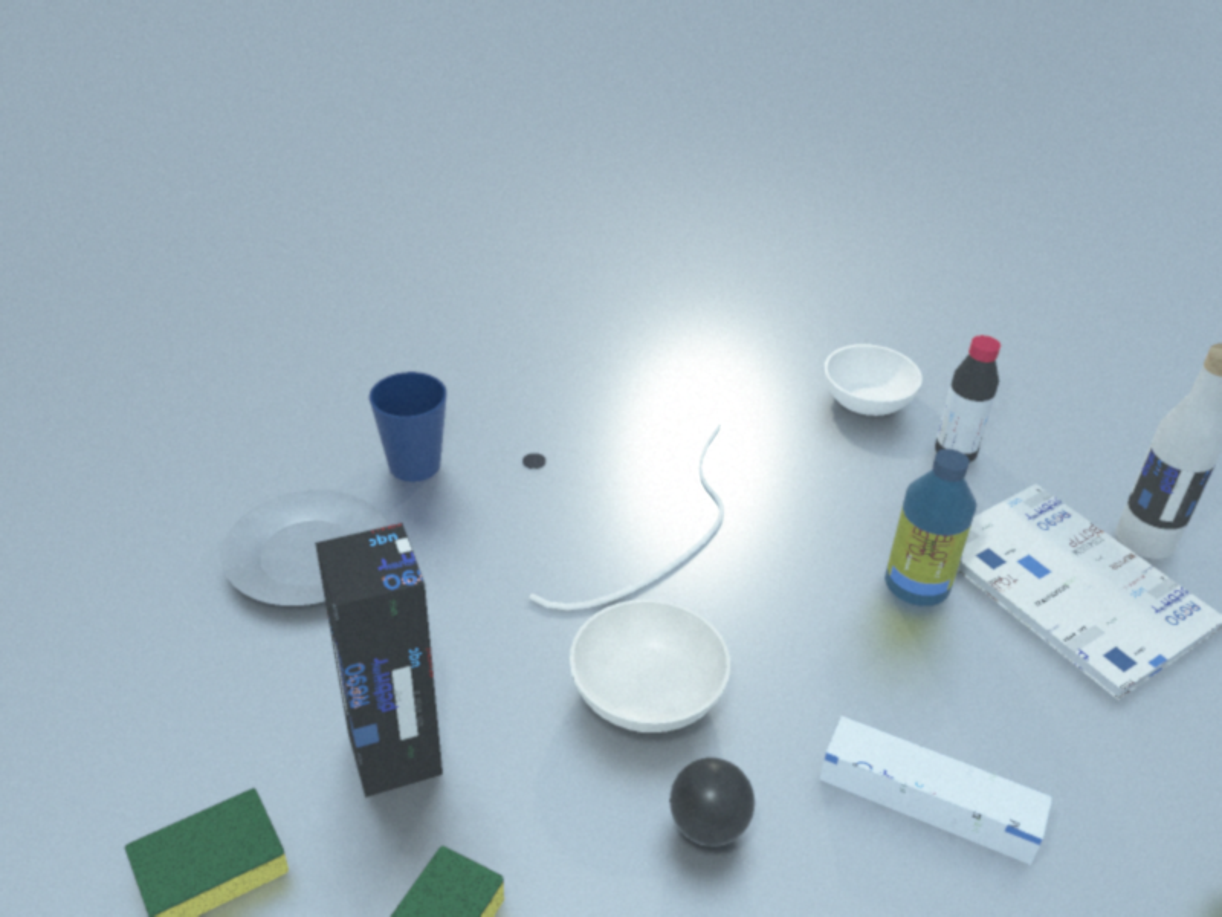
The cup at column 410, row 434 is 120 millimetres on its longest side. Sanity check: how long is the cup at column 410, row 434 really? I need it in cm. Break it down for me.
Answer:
Actual size = 12.0 cm (from the question)
Answer: 12.0 cm
